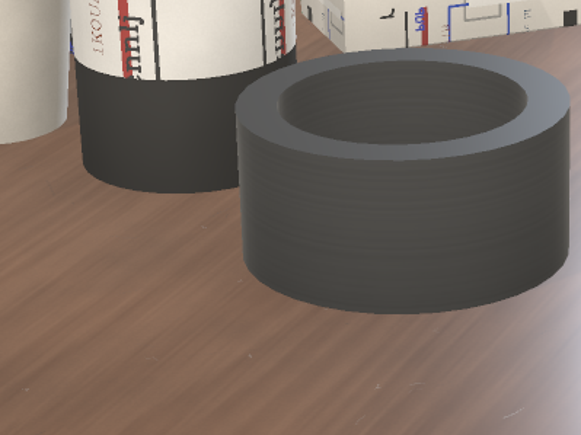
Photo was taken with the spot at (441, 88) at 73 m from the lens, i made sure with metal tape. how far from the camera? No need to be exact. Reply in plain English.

About 73 cm, going by the photo. Is 73 m a typo?

